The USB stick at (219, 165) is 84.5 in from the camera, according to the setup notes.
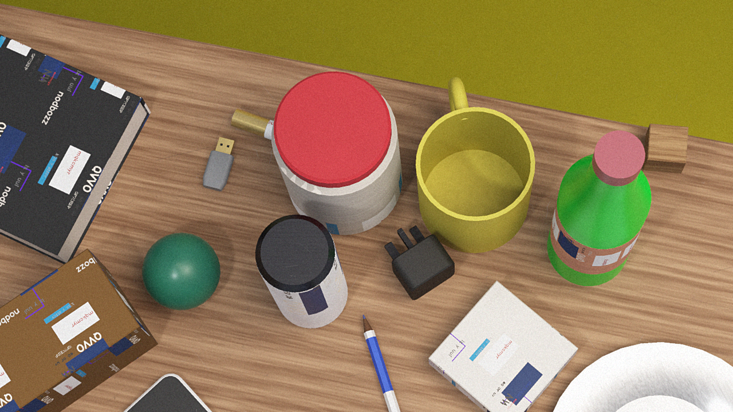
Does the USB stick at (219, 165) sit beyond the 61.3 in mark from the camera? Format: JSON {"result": true}
